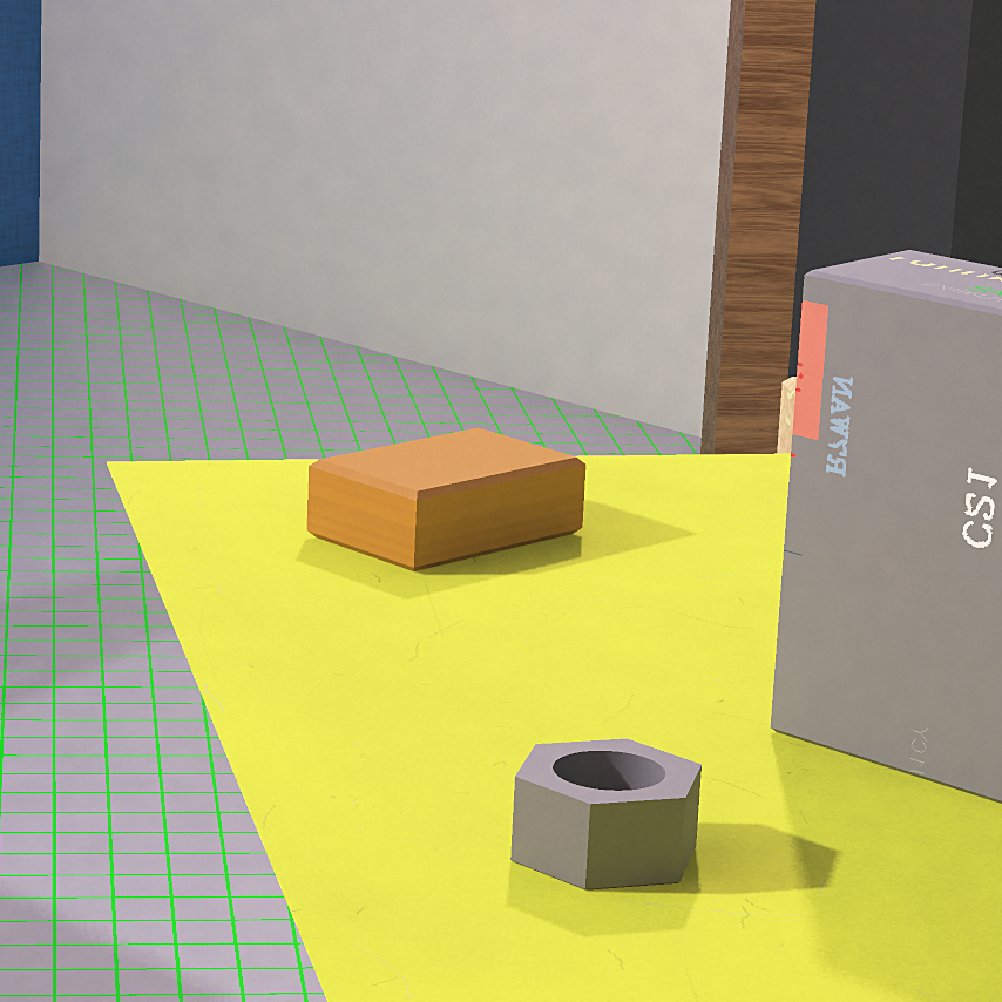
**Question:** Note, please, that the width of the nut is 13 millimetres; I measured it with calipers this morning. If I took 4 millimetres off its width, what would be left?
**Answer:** 9 millimetres.

